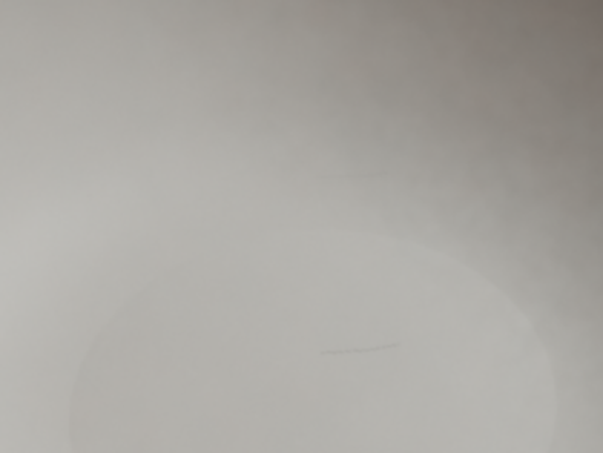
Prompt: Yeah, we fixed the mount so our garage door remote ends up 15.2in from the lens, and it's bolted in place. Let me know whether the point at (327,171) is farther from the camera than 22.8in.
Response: No.

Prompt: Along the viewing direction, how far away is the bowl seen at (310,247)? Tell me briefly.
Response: The camera is 17.9in from the bowl seen at (310,247).

